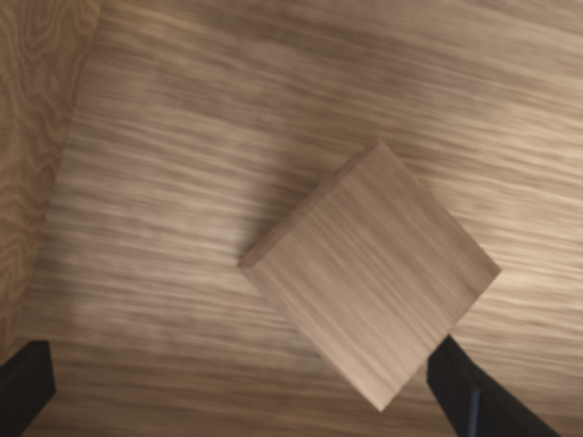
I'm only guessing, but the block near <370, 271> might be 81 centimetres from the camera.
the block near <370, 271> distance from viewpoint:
9.4 centimetres
